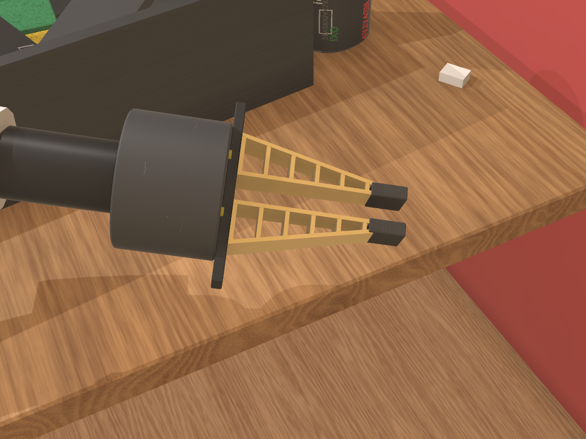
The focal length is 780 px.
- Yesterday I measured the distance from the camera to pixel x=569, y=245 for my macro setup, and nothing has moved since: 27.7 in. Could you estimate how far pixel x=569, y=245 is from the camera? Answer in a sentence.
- That's 27.7 in.
